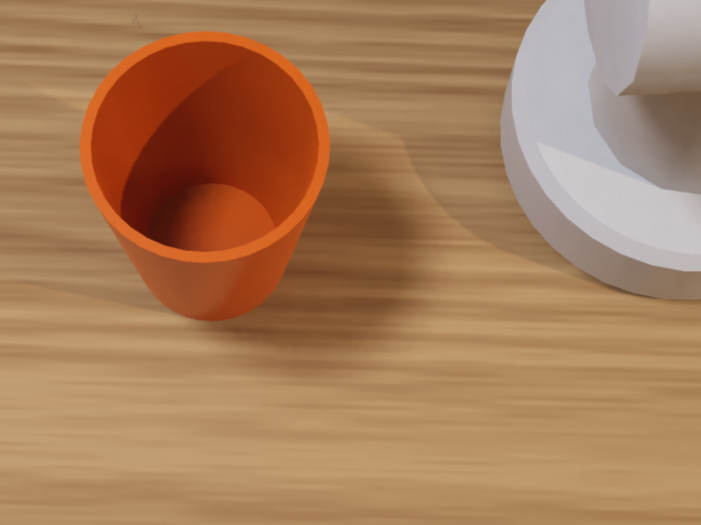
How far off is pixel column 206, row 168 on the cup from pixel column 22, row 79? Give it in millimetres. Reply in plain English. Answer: That's roughly 72 millimetres.
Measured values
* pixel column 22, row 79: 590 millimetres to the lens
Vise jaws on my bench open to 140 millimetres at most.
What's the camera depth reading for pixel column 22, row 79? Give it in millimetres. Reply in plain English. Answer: It's 590 millimetres.
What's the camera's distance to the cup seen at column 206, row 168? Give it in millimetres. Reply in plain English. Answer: It's 568 millimetres away.
